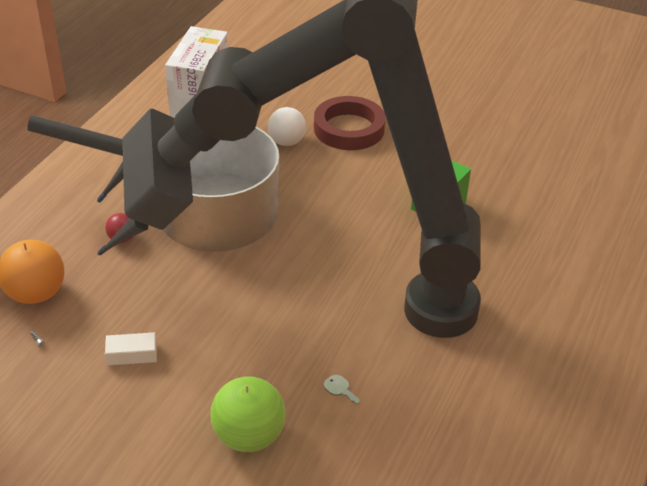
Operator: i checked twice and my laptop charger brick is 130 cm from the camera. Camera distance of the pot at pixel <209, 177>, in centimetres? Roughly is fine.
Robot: 146
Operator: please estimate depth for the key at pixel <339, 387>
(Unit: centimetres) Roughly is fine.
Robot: 118
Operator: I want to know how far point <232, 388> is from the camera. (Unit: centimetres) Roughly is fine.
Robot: 108
